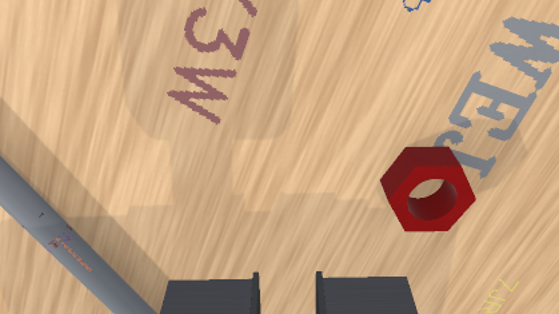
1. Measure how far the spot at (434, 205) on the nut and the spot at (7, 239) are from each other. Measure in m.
About 0.114m apart.
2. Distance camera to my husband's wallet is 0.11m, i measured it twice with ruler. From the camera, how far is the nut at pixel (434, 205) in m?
0.144m or so.
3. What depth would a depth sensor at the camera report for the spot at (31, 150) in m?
It's roughly 0.136m from the lens.
